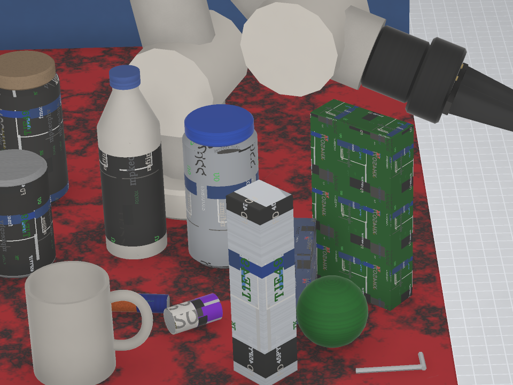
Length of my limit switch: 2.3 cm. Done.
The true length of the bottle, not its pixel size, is 20 cm.
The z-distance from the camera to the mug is 165 cm.
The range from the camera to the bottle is 184 cm.
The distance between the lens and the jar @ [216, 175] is 181 cm.
